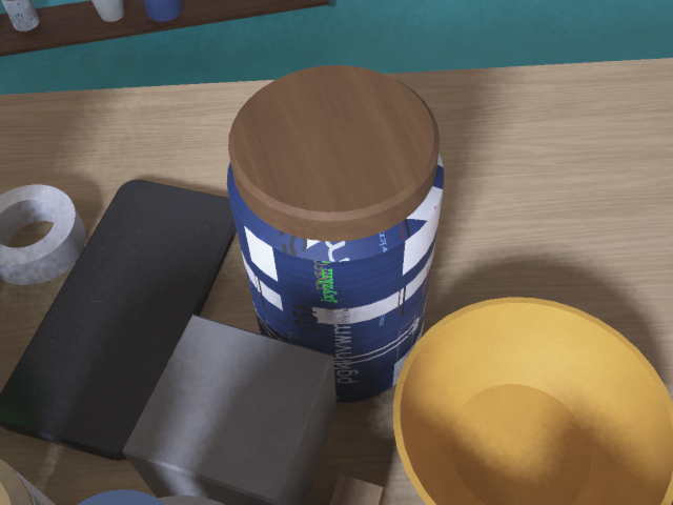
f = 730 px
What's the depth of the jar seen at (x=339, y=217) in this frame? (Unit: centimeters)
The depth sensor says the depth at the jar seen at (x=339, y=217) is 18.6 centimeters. 18.6
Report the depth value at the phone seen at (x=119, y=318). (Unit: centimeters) 29.5
